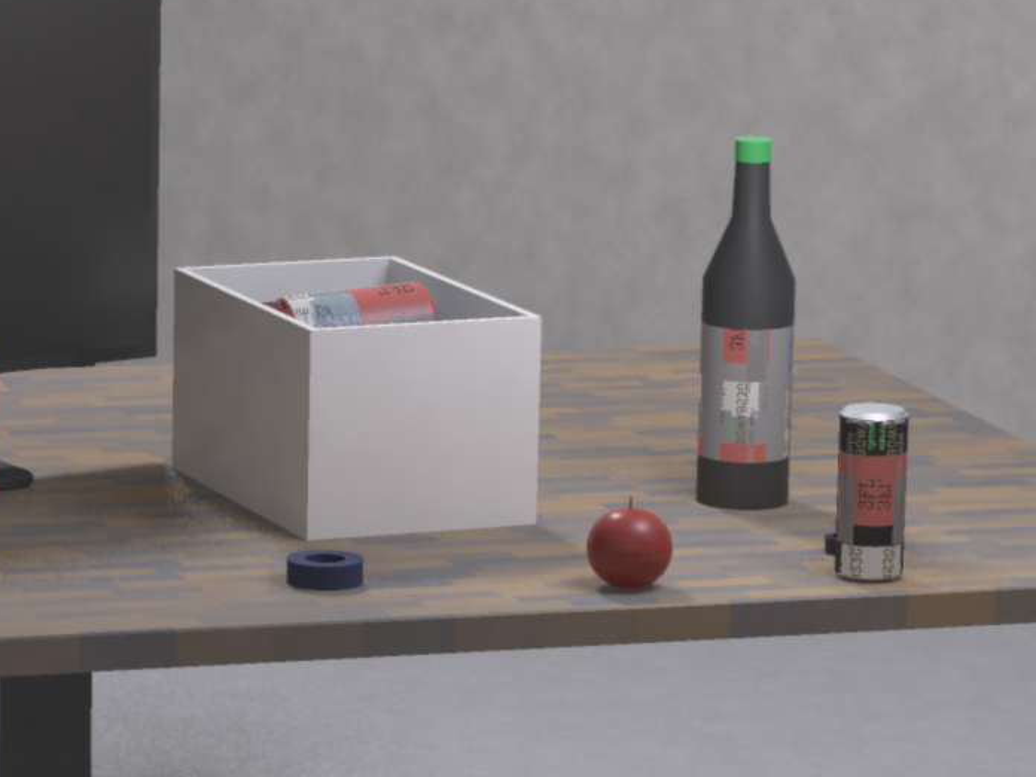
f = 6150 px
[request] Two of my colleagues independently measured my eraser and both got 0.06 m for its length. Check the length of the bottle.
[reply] 0.3 m.
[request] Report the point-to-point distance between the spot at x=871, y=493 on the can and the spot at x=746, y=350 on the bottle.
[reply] 0.29 m.
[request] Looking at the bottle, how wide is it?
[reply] 0.08 m.
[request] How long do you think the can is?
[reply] 0.14 m.
